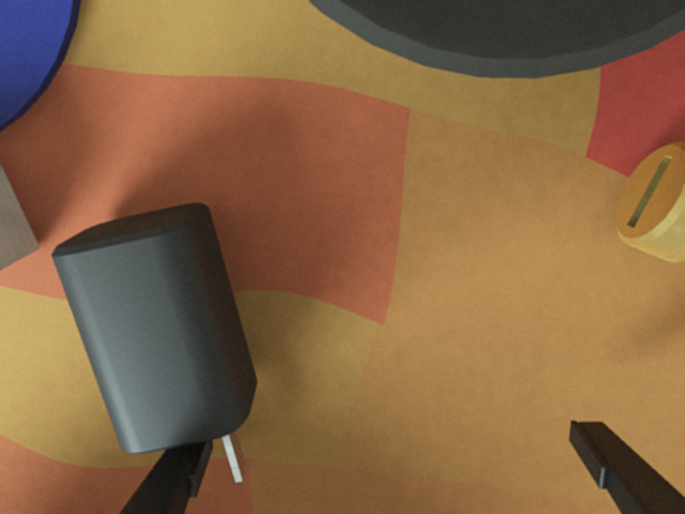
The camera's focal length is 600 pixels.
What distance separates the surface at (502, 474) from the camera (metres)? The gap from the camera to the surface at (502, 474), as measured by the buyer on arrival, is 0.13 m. Depth: 0.13 m.
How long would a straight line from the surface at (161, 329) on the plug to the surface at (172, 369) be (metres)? 0.007 m
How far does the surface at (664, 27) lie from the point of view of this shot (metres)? It's 0.081 m away.
